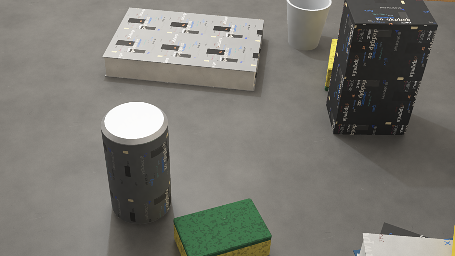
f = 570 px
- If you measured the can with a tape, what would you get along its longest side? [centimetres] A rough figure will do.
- roughly 13 centimetres
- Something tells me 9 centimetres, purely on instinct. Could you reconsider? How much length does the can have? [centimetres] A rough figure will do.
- roughly 13 centimetres
